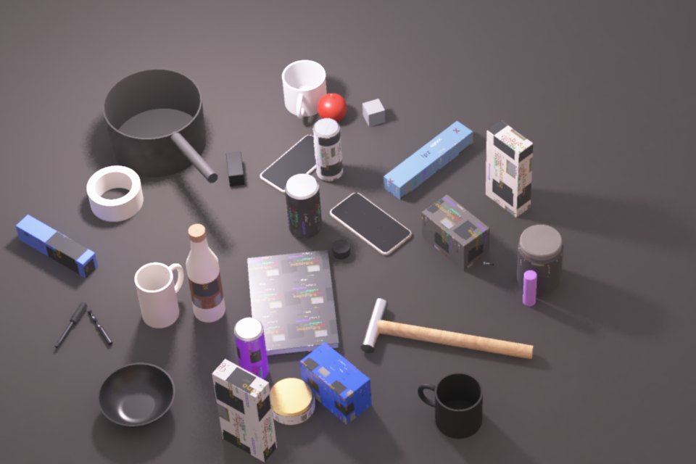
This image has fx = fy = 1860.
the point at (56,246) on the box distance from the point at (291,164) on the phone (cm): 50
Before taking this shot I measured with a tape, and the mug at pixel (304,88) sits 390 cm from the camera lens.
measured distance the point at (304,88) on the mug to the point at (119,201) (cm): 50
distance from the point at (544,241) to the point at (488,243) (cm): 15
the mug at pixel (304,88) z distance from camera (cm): 390
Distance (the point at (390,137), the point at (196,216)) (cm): 44
